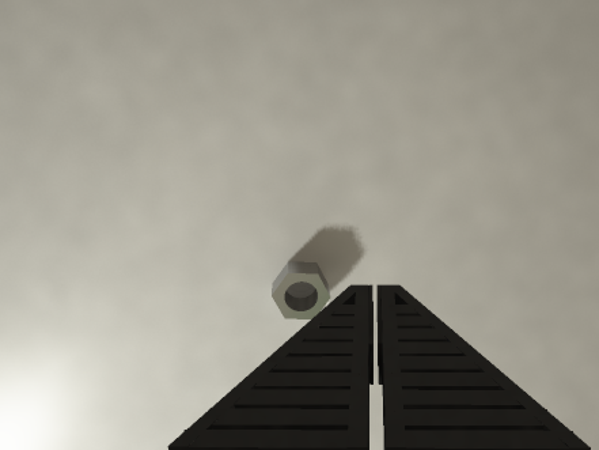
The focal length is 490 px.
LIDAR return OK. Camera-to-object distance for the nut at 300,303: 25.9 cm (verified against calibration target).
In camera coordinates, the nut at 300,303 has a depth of 25.9 cm.
